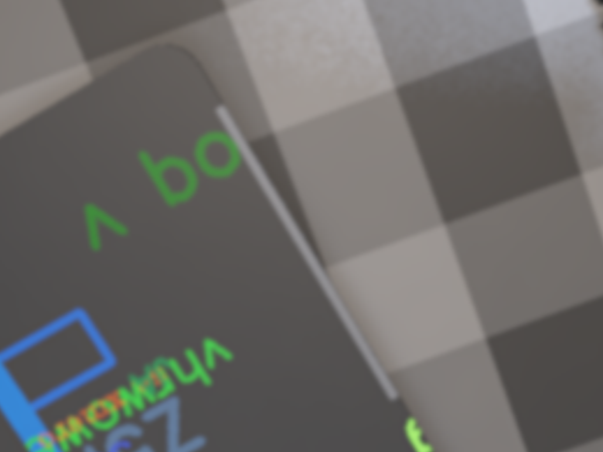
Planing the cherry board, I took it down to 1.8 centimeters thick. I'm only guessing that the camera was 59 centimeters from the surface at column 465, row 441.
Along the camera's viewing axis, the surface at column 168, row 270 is 12 centimeters out.
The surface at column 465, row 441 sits 13 centimeters from the camera.
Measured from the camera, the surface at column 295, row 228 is 12 centimeters away.
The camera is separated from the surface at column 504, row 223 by 12 centimeters.
